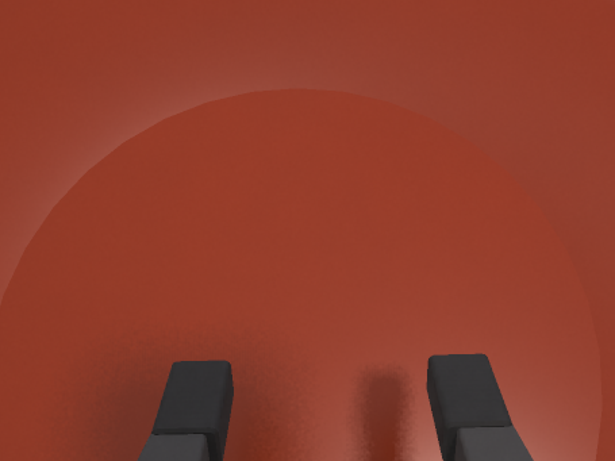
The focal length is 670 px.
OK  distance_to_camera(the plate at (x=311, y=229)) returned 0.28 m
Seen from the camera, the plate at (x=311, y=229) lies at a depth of 0.28 m.
